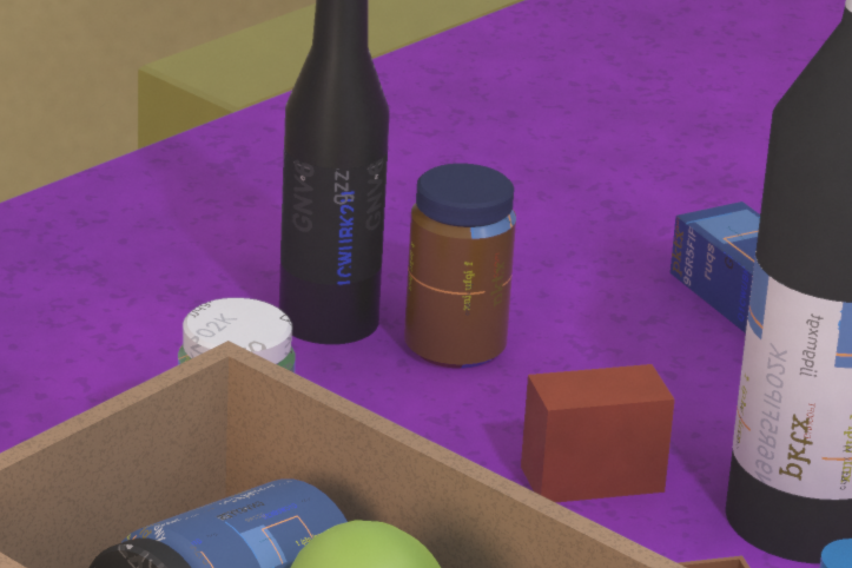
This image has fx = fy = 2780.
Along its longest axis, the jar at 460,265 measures 0.12 m.
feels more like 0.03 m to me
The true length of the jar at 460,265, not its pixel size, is 0.12 m.
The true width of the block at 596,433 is 0.08 m.
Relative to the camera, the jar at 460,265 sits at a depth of 1.57 m.
